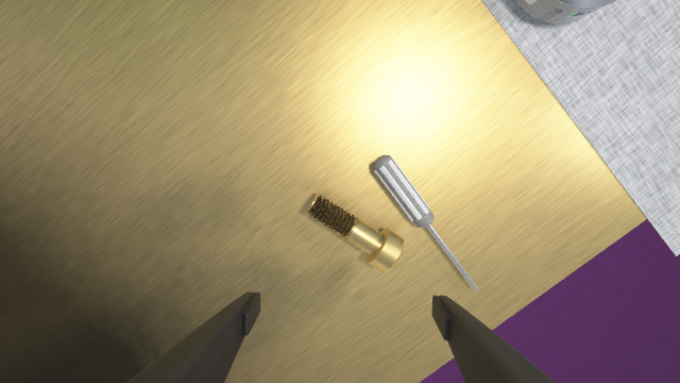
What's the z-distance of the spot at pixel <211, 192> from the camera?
0.243 m.

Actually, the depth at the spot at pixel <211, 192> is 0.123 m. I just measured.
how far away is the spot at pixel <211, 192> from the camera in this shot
0.123 m.

